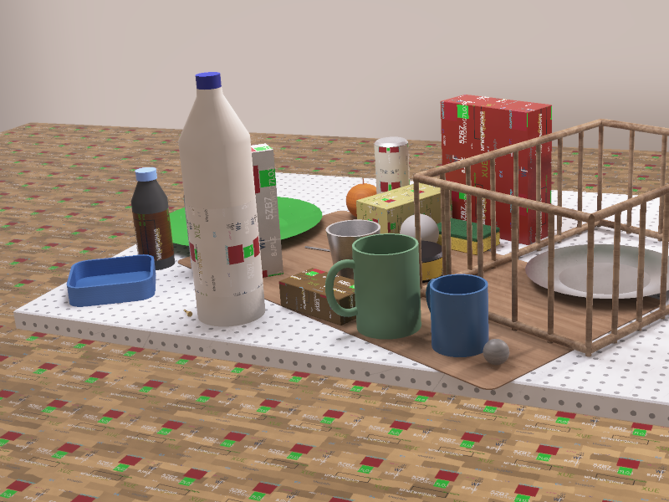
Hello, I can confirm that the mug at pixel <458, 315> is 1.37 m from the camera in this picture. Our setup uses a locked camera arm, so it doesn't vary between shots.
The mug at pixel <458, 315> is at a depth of 1.37 m.
